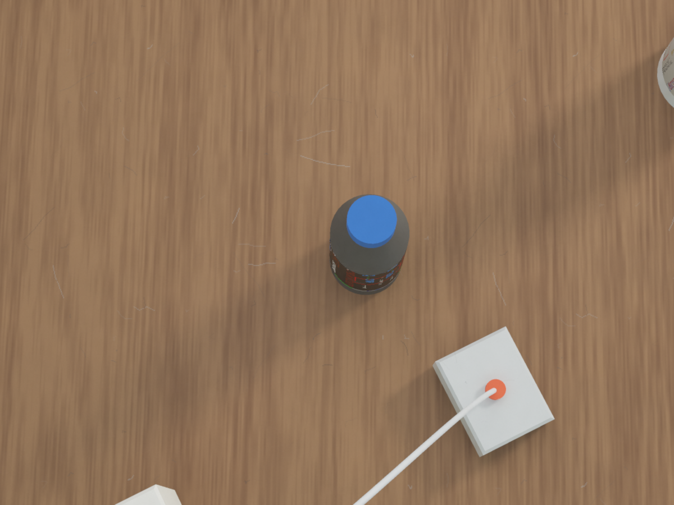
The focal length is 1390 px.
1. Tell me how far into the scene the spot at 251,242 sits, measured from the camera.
Close to 0.96 metres.
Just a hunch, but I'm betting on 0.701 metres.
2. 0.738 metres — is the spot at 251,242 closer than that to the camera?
No
